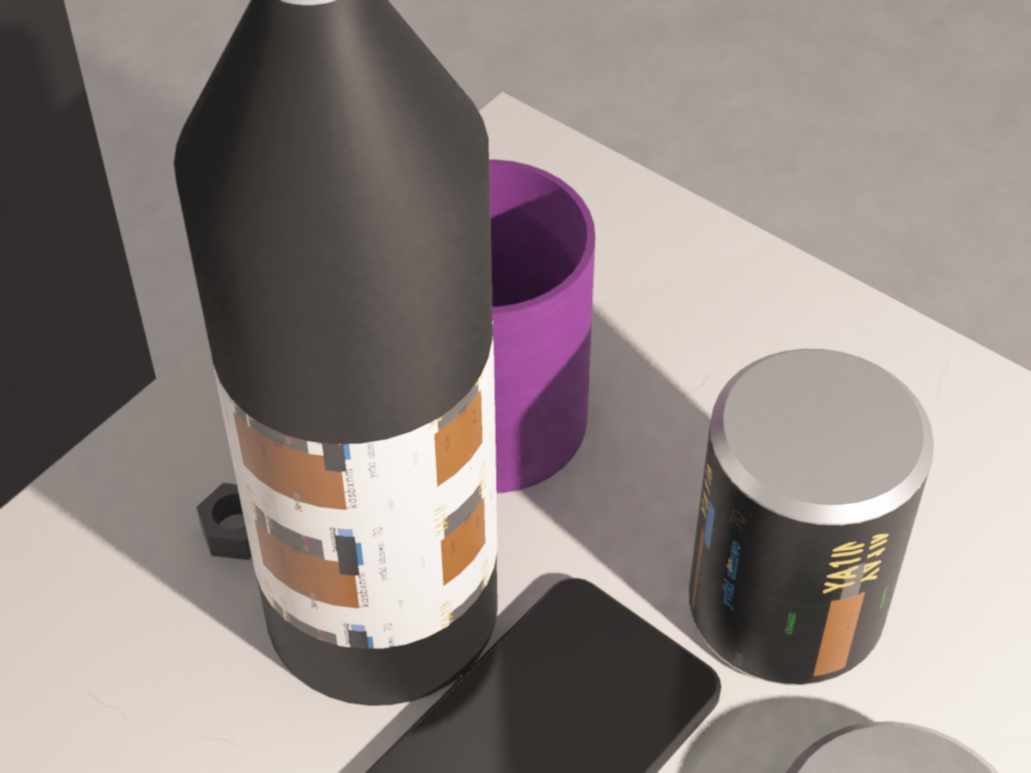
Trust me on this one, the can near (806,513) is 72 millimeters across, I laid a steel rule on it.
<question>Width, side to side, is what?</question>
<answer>72 millimeters</answer>
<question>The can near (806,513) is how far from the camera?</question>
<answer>Depth: 584 millimeters.</answer>
